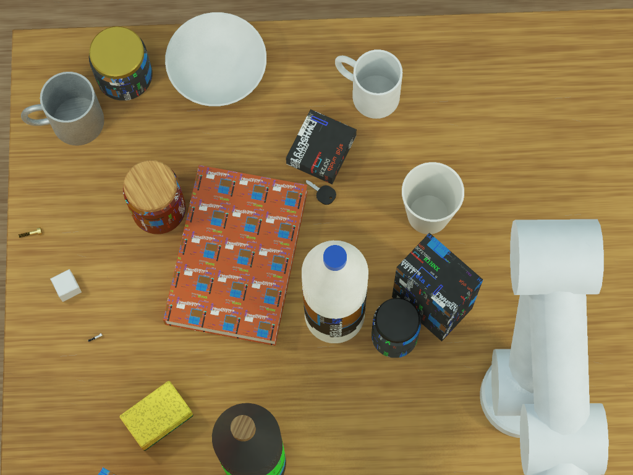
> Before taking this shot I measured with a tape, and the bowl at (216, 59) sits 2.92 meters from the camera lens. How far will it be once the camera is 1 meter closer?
1.92 meters
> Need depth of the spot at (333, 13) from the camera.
4.06 meters
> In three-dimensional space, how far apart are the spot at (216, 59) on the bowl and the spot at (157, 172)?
0.33 meters
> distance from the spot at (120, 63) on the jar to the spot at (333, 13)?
1.37 meters
